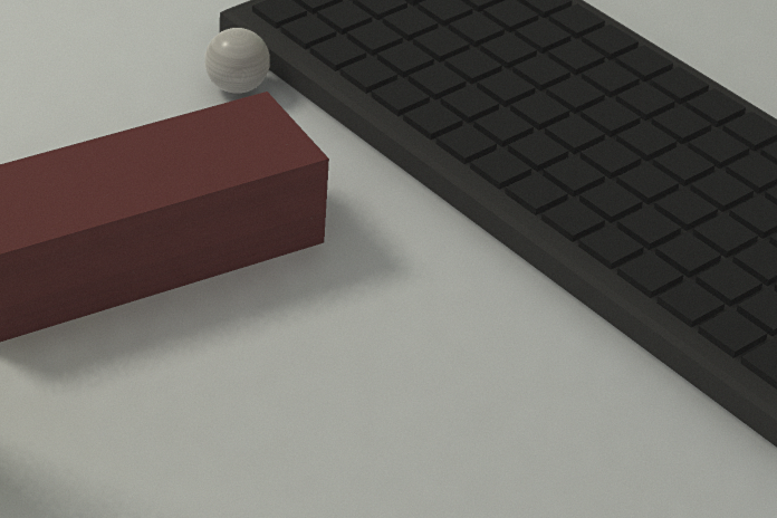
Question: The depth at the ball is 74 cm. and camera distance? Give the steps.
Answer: Distance from the camera = 74.0 cm (your figure)
No estimate is needed, so the answer is 74.0 cm.
